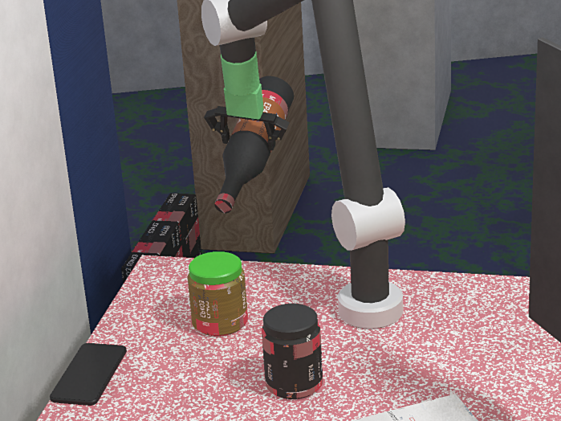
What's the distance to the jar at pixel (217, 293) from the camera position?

192 cm

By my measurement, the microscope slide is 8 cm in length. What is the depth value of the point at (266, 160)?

225 cm

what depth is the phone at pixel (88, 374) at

187 cm

